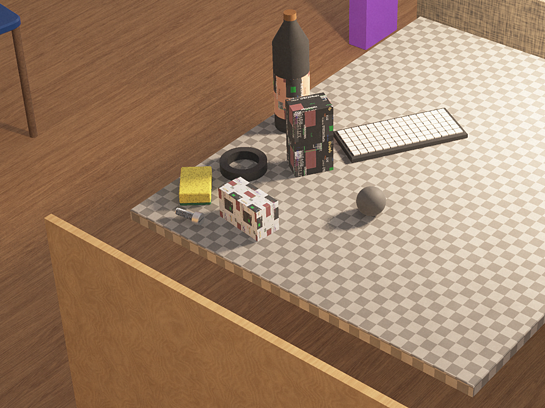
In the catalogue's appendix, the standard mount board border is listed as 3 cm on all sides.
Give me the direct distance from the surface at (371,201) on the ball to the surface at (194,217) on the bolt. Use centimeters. 39 cm
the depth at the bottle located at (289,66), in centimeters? Approximately 298 cm.
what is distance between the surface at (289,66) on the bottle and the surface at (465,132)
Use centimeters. Approximately 46 cm.
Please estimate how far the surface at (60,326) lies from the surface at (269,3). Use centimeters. It comes to 203 cm.
